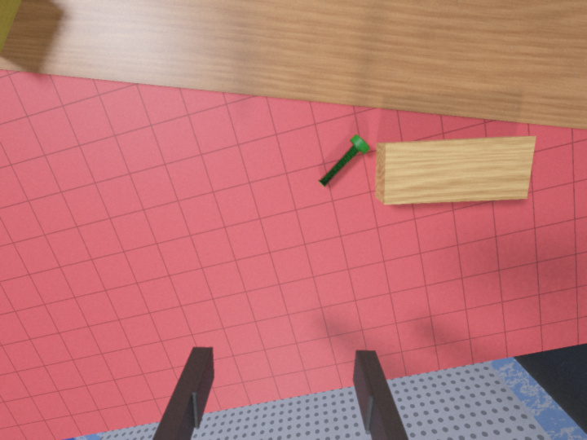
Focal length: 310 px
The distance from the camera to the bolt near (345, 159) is 0.17 meters.
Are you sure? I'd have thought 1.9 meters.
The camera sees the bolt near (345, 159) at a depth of 0.17 meters.
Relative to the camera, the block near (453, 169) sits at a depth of 0.156 meters.
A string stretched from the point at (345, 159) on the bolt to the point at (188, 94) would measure 0.094 meters.
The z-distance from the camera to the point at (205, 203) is 0.187 meters.
